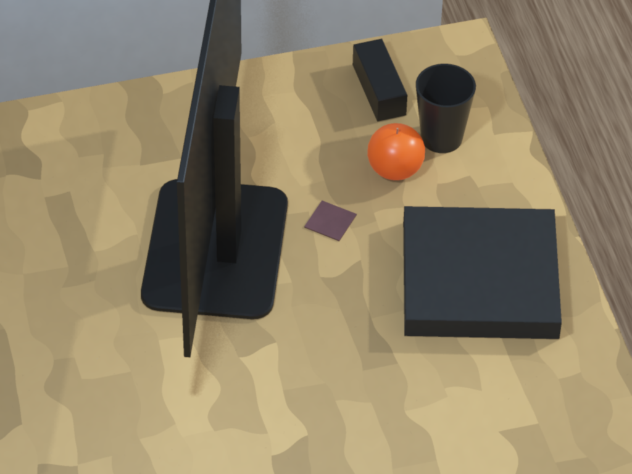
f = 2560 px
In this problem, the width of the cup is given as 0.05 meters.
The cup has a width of 0.05 meters.
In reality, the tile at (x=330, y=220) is 0.04 meters wide.
